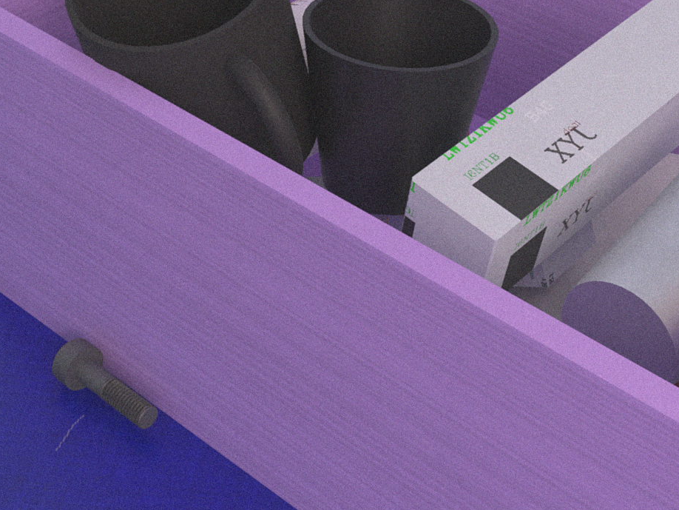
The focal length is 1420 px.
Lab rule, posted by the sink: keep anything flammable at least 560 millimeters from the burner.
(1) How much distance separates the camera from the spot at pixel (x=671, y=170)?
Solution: 697 millimeters
